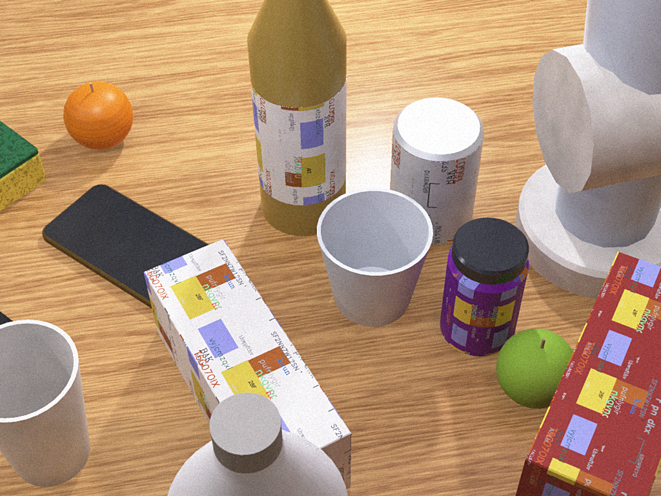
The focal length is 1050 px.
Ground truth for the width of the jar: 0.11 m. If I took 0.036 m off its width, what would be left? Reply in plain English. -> Going by the figure you gave, it's 0.074 m.
